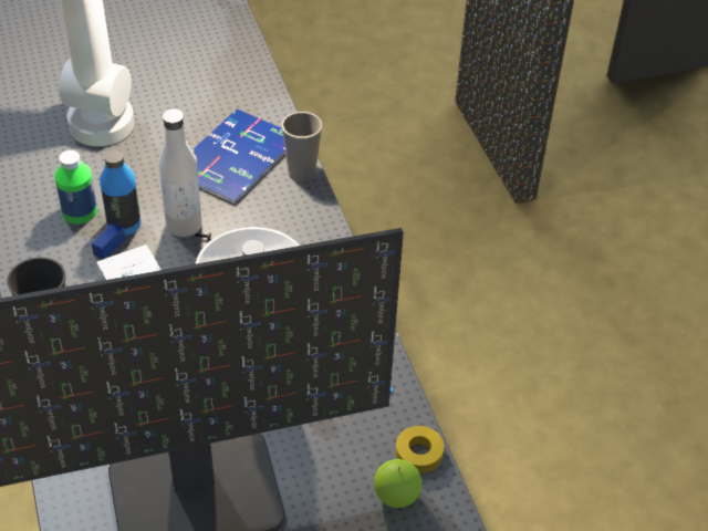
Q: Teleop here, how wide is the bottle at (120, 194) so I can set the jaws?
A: 0.06 metres
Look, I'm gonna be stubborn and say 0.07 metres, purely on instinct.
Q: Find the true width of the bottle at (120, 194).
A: 0.06 metres
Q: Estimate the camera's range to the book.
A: 2.11 metres
